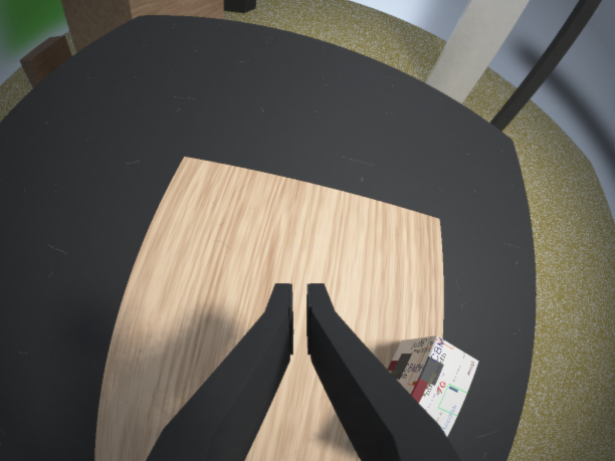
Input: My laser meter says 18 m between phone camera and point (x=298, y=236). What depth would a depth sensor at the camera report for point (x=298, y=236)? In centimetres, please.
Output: Roughly 18.2 centimetres. The 18 m figure must have the wrong number or unit.
